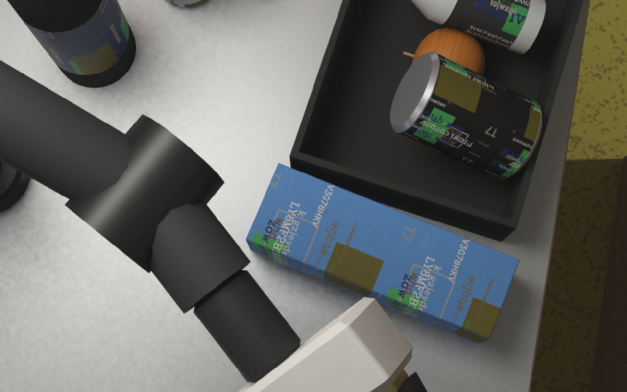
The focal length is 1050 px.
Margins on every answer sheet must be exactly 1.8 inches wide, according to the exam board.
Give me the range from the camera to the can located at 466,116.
34 inches
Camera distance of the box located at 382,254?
35 inches
